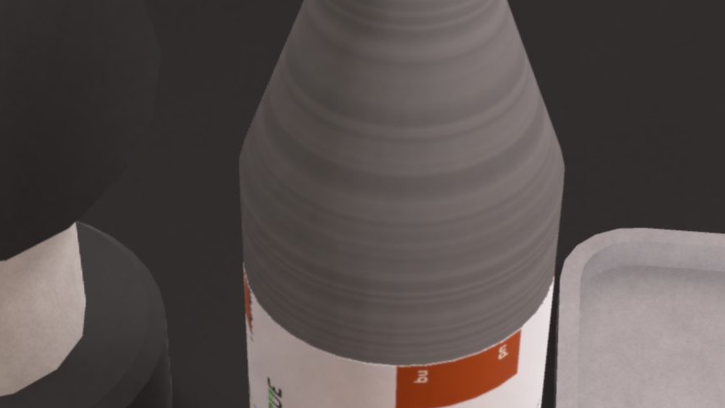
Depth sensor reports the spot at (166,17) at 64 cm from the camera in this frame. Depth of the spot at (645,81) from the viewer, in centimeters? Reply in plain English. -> The distance between the lens and the spot at (645,81) is 61.5 cm.
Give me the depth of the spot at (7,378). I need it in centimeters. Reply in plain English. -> The range from the camera to the spot at (7,378) is 45.1 cm.
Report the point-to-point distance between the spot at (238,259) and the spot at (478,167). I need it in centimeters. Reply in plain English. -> The Euclidean distance from the spot at (238,259) to the spot at (478,167) measures 22.8 cm.
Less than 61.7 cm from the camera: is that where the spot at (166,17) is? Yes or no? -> No
